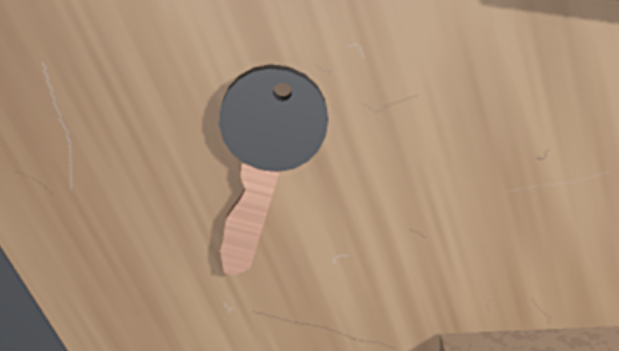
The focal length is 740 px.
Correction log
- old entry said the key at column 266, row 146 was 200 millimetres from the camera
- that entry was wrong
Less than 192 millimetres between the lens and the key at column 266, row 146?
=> Yes.
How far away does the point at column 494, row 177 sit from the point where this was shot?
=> 168 millimetres.
